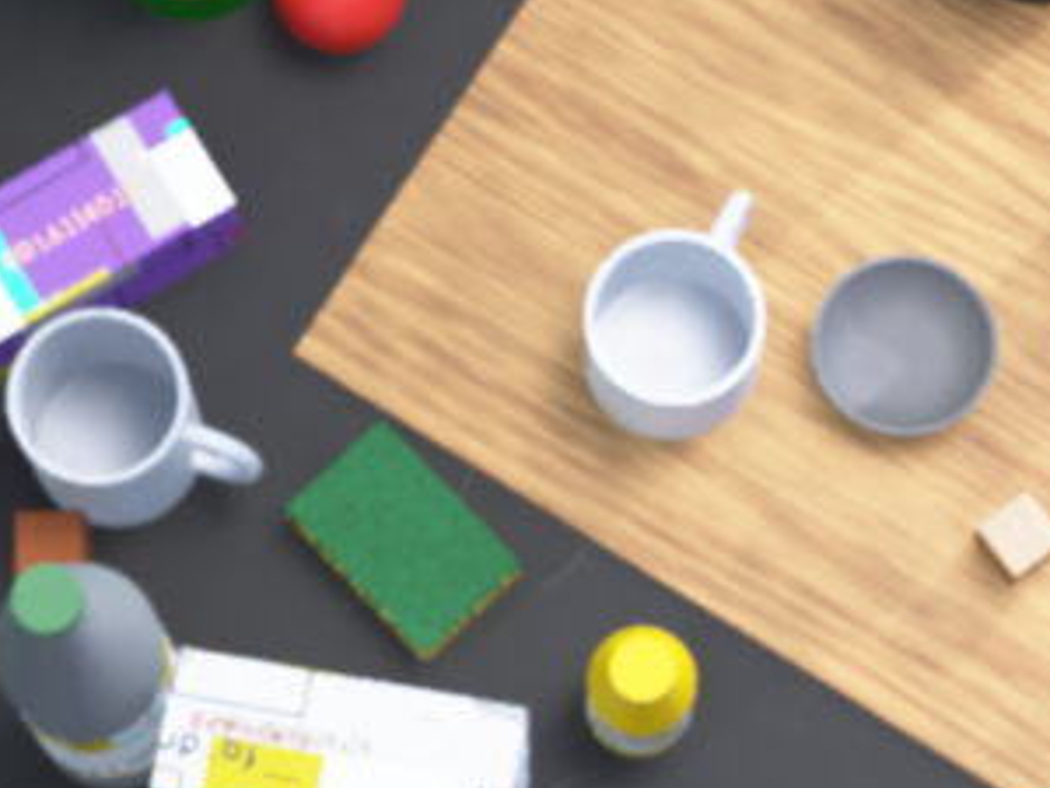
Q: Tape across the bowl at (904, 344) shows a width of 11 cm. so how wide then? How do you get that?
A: Physical size ≈ 11.0 cm (from the question)
There's nothing to calculate: the width is 11.0 cm.
